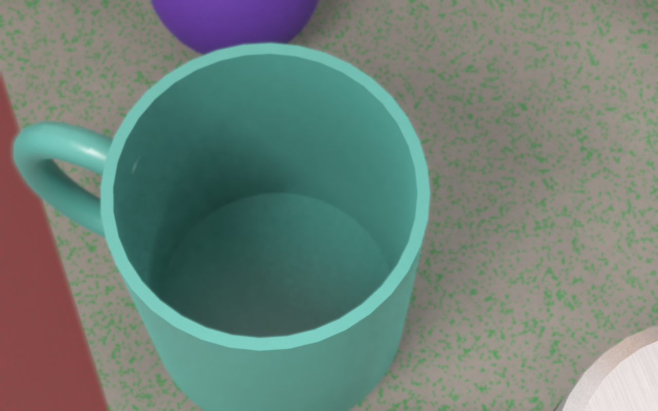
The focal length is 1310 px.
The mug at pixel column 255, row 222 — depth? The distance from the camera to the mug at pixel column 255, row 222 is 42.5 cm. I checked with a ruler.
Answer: 42.5 cm
